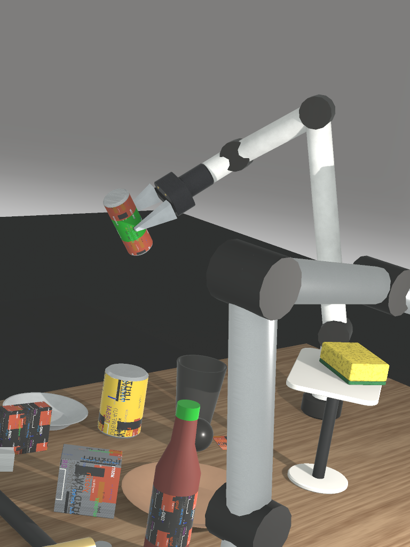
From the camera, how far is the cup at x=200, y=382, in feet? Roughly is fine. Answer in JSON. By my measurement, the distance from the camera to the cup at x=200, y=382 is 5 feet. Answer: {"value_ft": 5}
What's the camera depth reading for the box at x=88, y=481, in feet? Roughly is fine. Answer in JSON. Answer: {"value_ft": 4}
